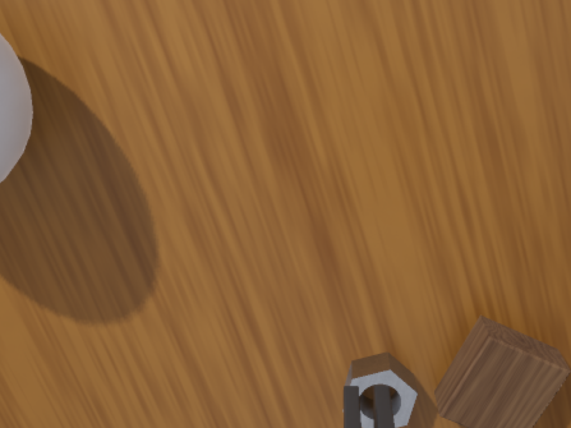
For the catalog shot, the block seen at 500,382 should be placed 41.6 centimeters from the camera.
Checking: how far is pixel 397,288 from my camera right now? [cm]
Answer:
25
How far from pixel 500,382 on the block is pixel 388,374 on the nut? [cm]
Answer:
4.1
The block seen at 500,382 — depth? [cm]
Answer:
23.9
